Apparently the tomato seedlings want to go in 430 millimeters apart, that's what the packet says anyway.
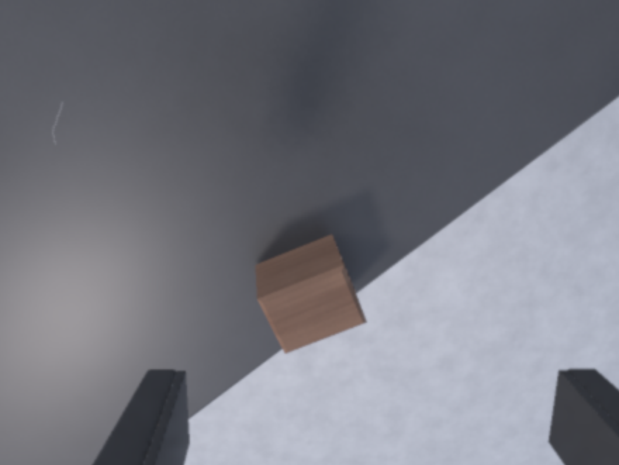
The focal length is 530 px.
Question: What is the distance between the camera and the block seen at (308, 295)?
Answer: About 143 millimeters from the camera.

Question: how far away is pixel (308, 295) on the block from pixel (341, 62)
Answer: About 62 millimeters apart.

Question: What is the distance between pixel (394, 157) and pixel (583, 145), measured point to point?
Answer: roughly 1223 millimeters

